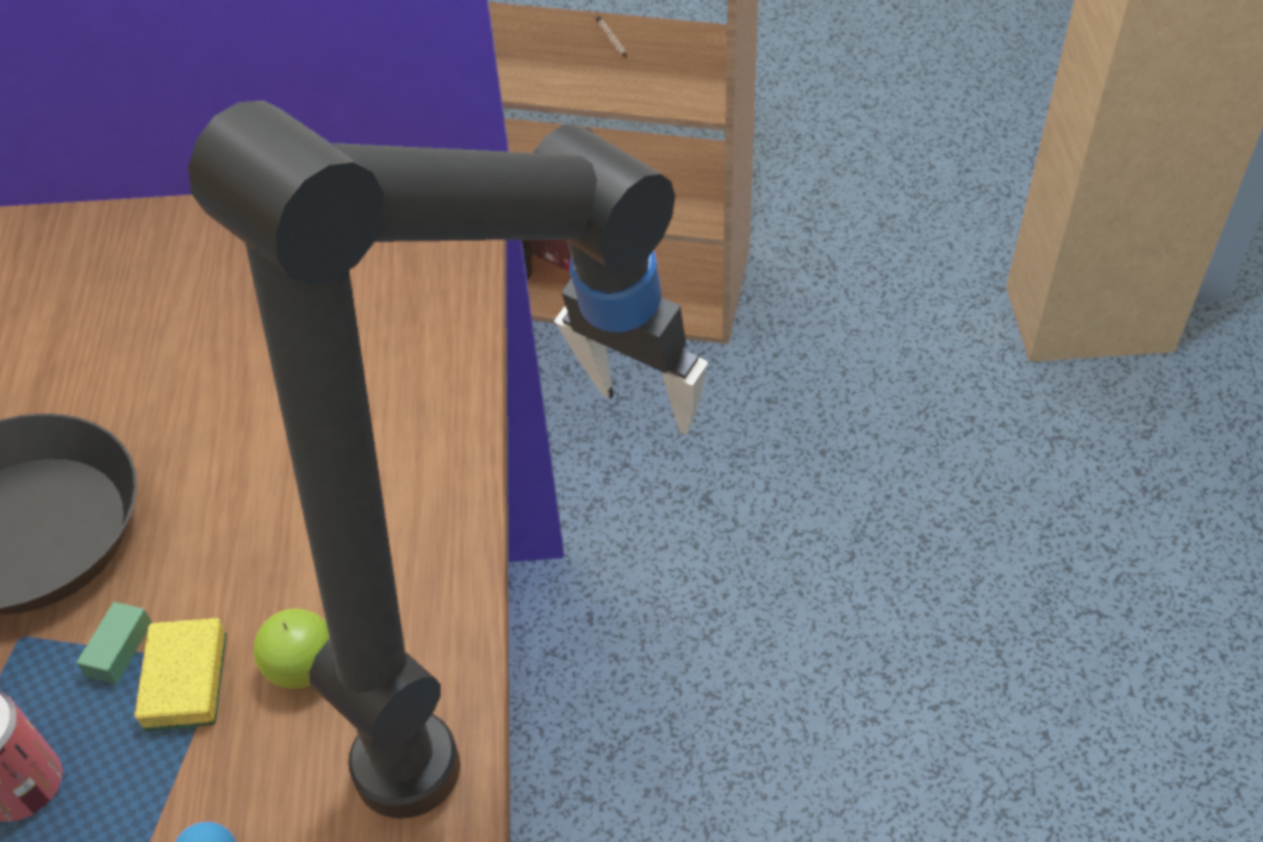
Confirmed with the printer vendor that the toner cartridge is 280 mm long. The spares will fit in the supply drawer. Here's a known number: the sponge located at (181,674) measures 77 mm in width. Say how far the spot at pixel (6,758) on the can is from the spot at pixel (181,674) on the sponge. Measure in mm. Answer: 174 mm
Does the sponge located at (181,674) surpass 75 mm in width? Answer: yes
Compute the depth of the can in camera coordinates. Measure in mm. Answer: 1193 mm
